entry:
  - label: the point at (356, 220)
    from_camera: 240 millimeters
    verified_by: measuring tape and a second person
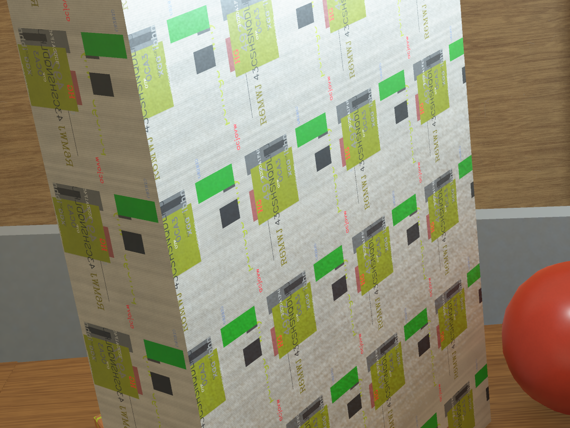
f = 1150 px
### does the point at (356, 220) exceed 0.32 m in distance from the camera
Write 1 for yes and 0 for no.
0

